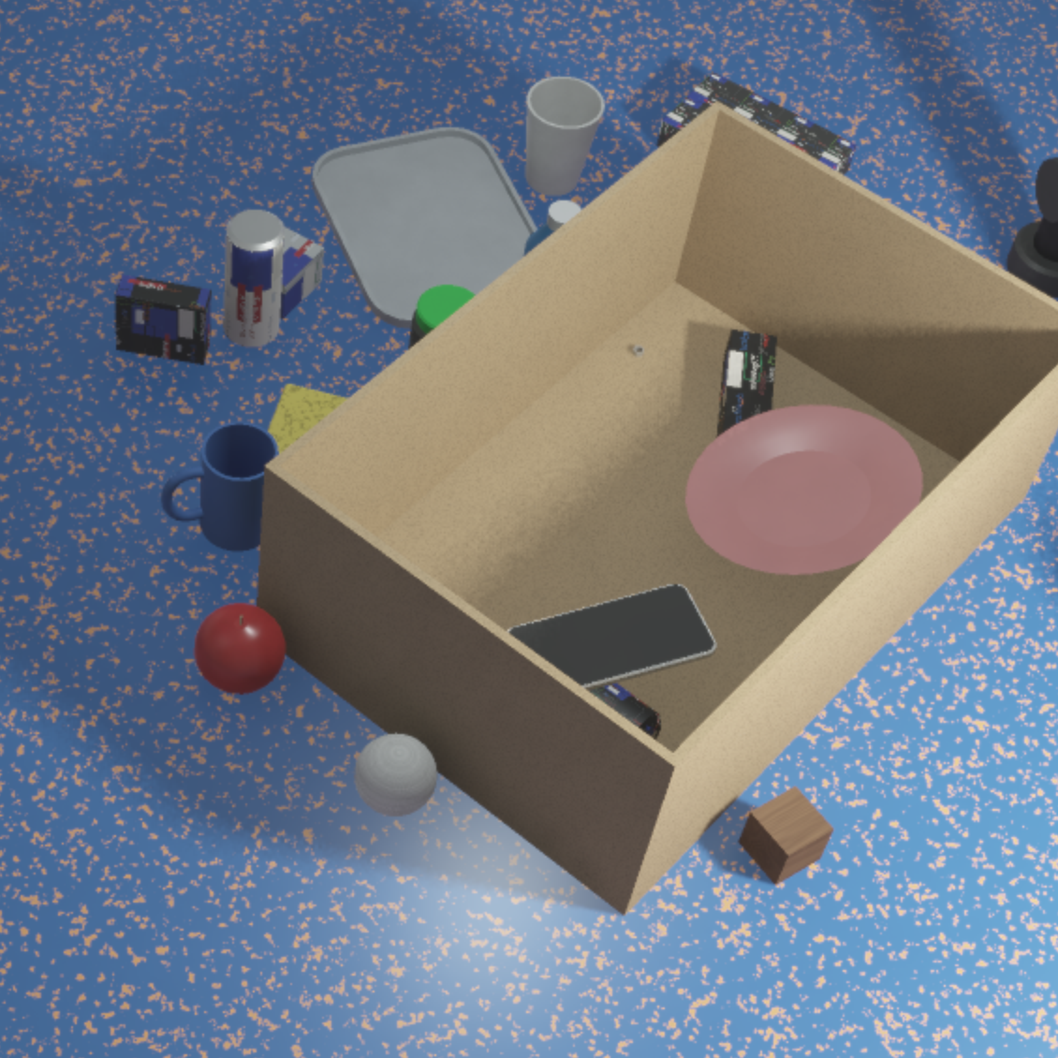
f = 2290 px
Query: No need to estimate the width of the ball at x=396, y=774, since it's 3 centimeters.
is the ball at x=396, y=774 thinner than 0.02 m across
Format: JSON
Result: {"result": false}
